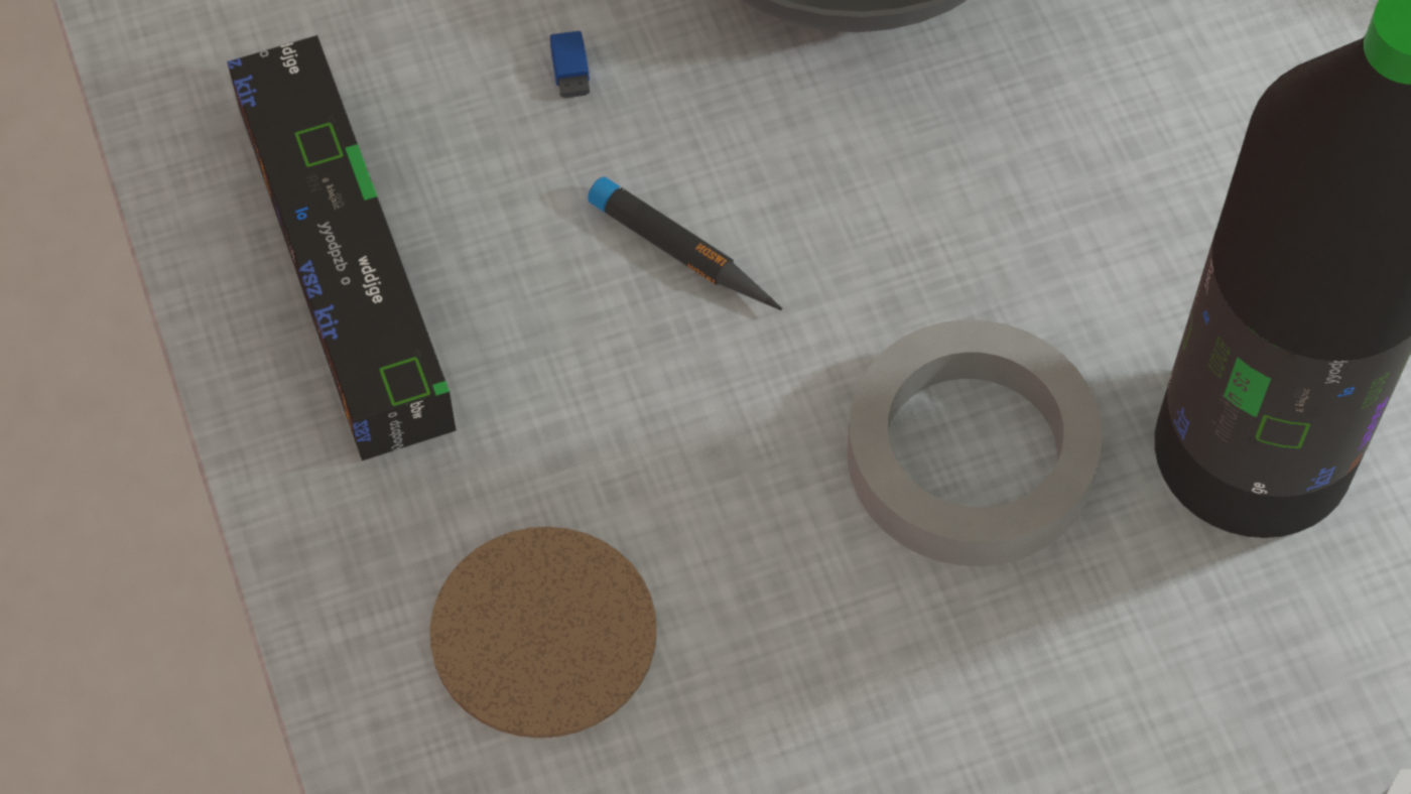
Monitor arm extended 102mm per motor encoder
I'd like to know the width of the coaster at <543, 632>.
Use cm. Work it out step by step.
Distance ≈ 114.5 cm
Edge pixels: (430, 632), (656, 632)
Apparent span = 656 − 430 = 226 px
Focal length ≈ 2720 px
Actual span = distance × apparent span / focal length = 114.5 × 226 / 2720 = 9.5 cm
